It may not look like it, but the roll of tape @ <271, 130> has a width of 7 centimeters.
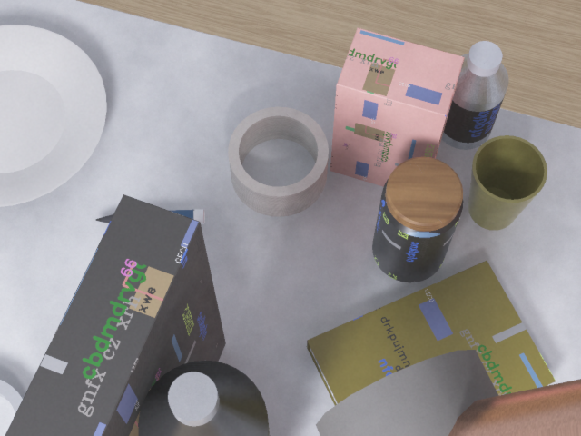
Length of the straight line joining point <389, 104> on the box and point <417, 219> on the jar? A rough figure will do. 8 centimeters
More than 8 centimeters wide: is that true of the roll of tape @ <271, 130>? no
